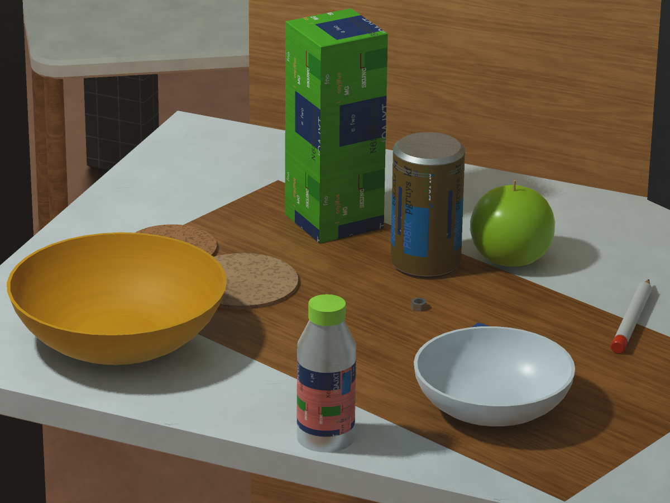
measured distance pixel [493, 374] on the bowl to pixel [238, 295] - 0.27 metres
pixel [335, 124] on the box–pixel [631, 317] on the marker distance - 0.33 metres
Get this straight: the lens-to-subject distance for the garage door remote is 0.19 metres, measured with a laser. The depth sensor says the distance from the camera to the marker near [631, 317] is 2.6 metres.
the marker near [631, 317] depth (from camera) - 2.6 metres
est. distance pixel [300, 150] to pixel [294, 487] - 0.87 metres
